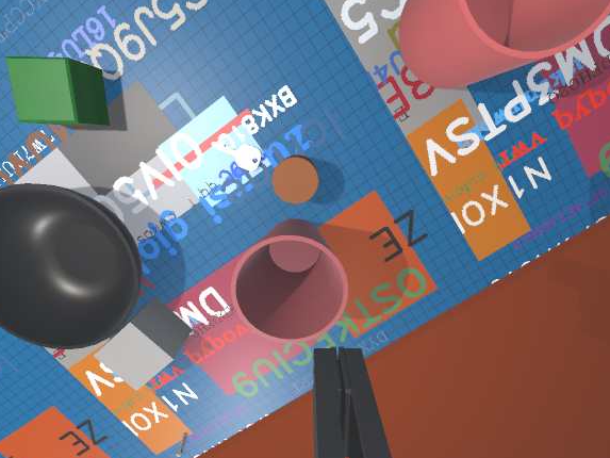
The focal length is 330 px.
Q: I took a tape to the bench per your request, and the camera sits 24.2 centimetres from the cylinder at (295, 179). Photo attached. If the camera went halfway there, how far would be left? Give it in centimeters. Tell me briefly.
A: That comes to 12.1 cm.
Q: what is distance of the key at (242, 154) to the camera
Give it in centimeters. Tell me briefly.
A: It's 27.2 cm away.
